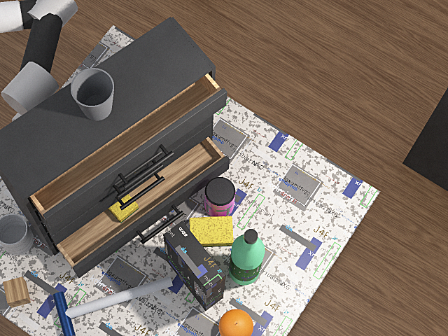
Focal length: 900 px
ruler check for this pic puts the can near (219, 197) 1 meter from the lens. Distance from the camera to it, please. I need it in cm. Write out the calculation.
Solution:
Distance = 100.0 cm, as given
There's nothing to calculate: the depth is 100.0 cm.
